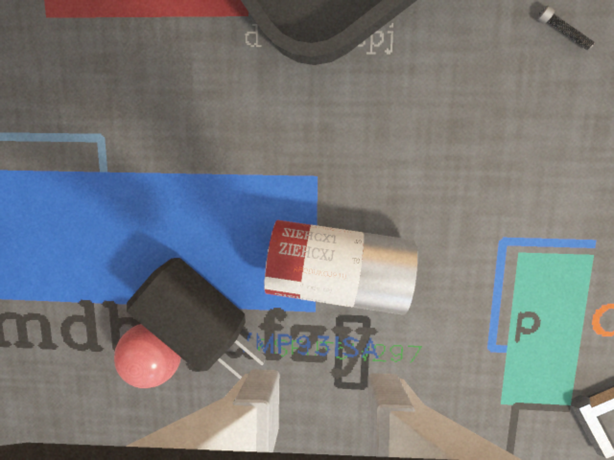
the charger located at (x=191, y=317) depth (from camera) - 0.193 m
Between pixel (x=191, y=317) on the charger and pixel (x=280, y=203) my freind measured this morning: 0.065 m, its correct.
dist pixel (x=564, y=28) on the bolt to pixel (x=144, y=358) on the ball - 0.226 m
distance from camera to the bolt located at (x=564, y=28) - 0.178 m
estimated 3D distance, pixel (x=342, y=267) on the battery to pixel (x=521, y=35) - 0.122 m
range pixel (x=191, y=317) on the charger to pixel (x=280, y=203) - 0.065 m
